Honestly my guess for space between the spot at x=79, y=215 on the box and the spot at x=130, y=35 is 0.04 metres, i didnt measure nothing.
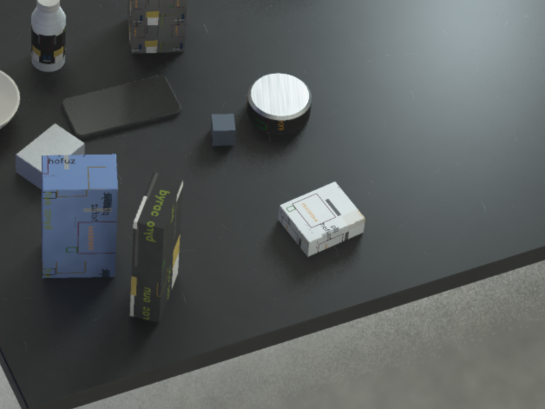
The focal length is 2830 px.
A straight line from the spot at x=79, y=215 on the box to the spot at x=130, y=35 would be 0.42 metres long.
